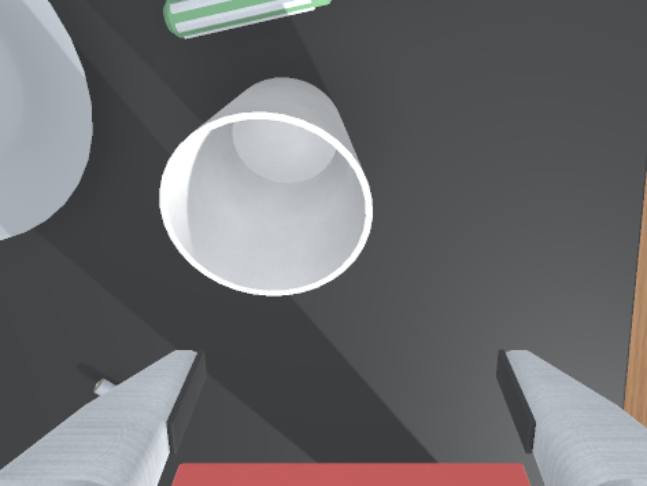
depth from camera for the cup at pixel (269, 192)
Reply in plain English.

Roughly 32.4 cm.

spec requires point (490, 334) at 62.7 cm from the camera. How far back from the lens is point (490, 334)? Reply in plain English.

39.4 cm, roughly.

